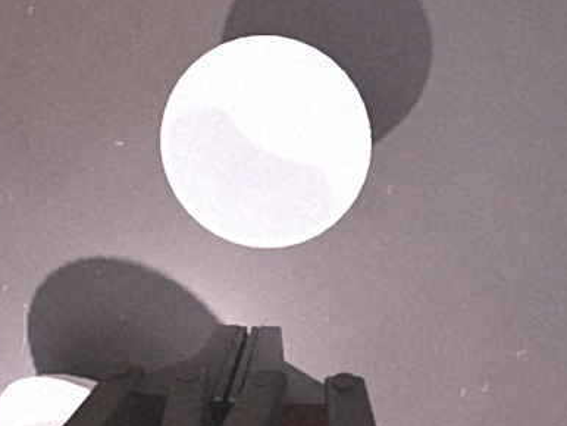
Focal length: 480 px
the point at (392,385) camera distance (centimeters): 26.1
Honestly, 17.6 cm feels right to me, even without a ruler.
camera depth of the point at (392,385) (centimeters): 26.1
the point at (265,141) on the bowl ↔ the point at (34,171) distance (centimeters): 14.1
